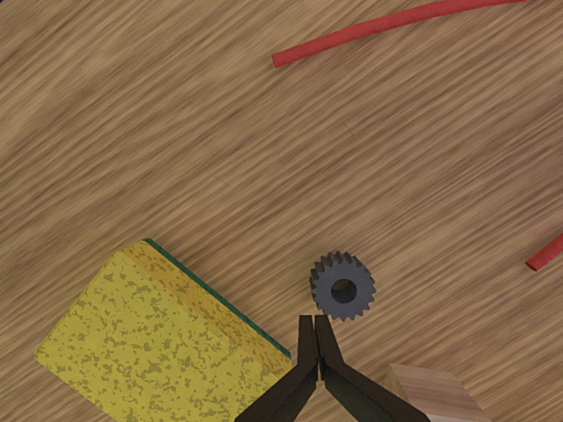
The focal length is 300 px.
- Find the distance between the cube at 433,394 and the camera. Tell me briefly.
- It's roughly 15.8cm from the lens.
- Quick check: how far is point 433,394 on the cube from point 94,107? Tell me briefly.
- The distance is about 23.6cm.
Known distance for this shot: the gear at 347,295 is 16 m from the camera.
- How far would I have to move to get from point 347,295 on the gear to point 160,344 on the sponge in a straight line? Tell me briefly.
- Roughly 9.7cm in a straight line.
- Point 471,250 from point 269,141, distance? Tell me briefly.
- They're about 12.8cm apart.
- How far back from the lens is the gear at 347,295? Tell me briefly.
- It looks closer to 16.4cm, so I'd double-check that 16 m.
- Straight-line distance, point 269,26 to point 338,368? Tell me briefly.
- It's about 16.1cm.
